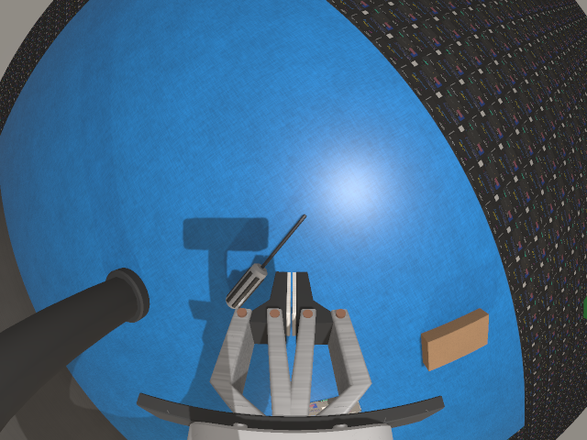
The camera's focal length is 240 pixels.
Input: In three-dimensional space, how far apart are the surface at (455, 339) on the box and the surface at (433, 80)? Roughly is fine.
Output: 109cm
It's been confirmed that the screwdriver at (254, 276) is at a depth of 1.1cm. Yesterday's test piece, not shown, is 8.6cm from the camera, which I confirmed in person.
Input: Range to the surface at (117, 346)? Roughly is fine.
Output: 34cm
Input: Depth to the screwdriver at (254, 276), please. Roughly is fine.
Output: 1.1cm can't be right. It looks like about 28cm.
